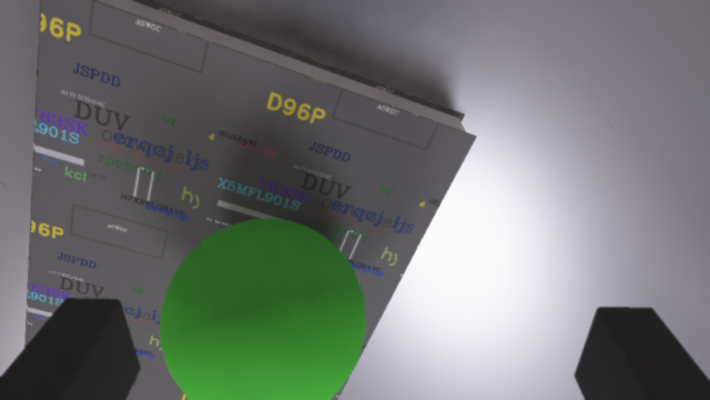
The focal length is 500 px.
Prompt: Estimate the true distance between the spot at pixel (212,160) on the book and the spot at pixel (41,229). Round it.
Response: 7 cm

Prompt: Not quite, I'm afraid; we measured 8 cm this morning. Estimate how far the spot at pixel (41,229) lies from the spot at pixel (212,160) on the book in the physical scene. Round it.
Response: 8 cm

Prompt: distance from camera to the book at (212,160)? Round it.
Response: 19 cm

